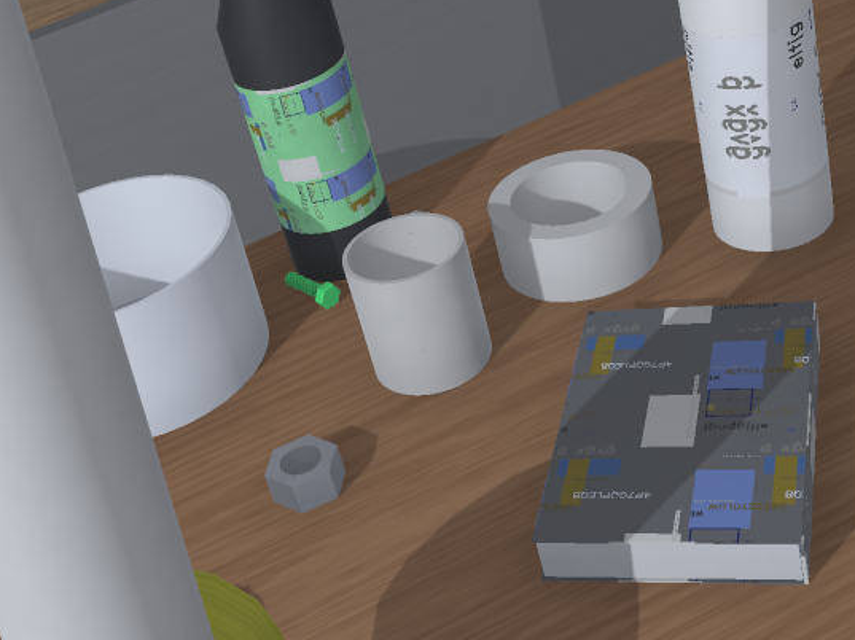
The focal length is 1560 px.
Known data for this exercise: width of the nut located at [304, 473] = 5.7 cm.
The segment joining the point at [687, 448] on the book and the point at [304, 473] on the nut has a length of 27.7 cm.
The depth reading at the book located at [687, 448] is 104.6 cm.
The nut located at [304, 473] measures 5.7 cm across.
